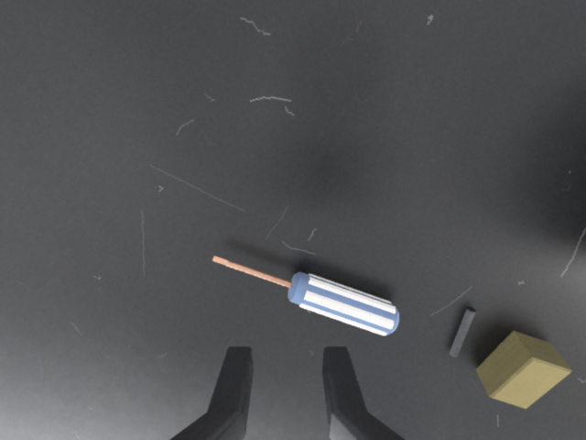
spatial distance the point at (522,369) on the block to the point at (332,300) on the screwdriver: 5.4 inches
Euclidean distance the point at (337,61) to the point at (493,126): 3.5 inches
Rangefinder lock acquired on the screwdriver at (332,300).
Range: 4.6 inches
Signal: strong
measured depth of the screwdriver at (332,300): 4.6 inches
